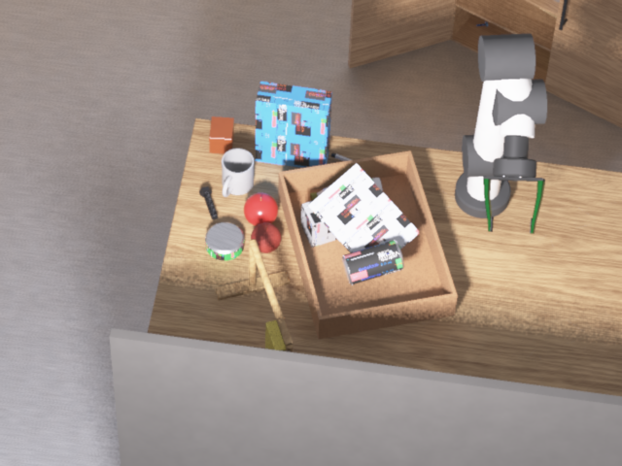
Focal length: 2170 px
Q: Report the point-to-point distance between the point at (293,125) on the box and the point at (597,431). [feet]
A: About 3.4 ft, straight-line.
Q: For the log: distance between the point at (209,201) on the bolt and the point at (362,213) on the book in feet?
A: Looks like 1.2 ft.
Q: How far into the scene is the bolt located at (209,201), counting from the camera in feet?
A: It's about 15.7 ft away.
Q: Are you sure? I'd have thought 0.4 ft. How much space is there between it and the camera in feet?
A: It's about 15.7 ft away.
